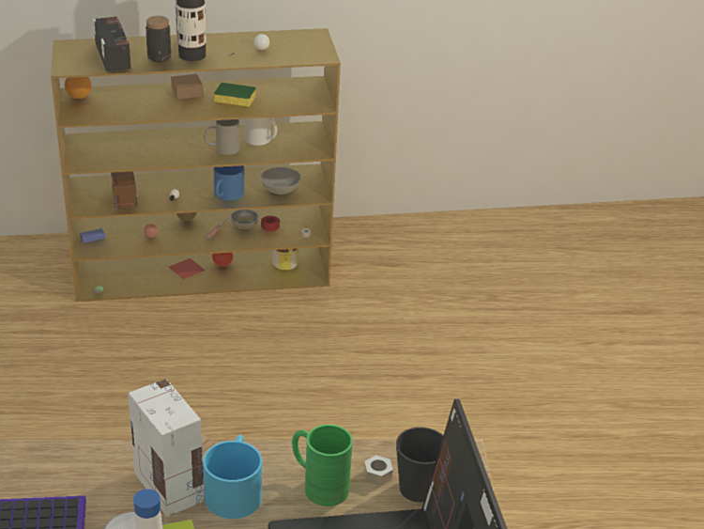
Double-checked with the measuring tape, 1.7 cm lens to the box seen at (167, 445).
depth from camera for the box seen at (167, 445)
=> It looks closer to 1.67 m, so I'd double-check that 1.7 cm.
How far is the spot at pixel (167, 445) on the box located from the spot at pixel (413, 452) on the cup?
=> Estimated: 0.38 m.
